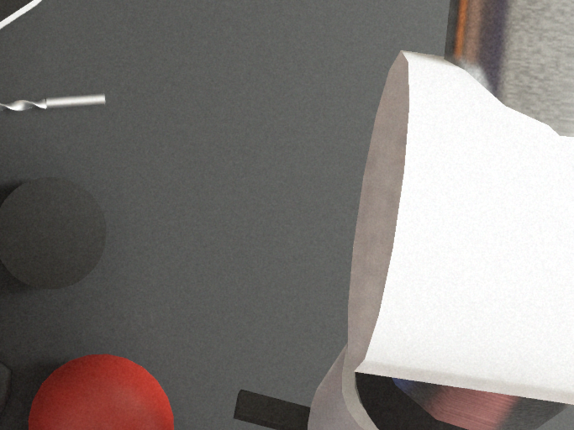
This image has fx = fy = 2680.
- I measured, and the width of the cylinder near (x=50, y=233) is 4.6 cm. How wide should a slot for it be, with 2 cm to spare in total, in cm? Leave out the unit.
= 6.6
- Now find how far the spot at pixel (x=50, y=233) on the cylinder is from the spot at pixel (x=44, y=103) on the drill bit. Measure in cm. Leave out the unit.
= 6.8
